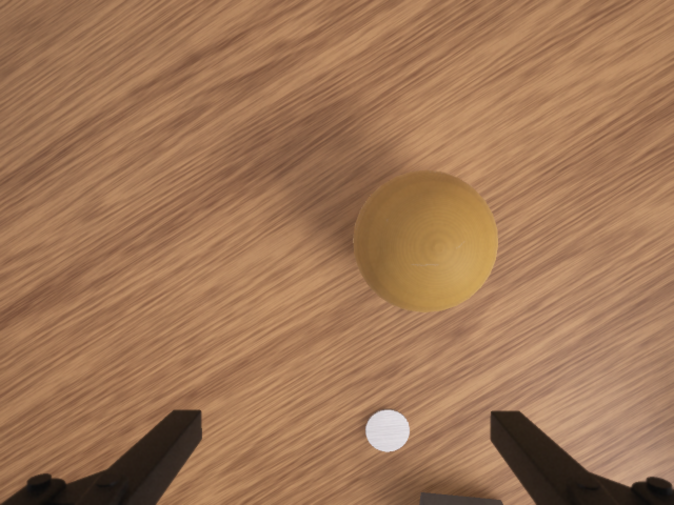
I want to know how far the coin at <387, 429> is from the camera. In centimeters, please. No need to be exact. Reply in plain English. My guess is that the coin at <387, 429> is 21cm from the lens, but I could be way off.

Around 25cm.

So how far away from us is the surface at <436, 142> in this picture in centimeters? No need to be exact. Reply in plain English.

24cm, roughly.

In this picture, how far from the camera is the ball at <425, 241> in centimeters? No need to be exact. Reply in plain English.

Approximately 18cm.

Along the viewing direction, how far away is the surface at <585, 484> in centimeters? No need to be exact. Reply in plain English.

Maybe 9cm.

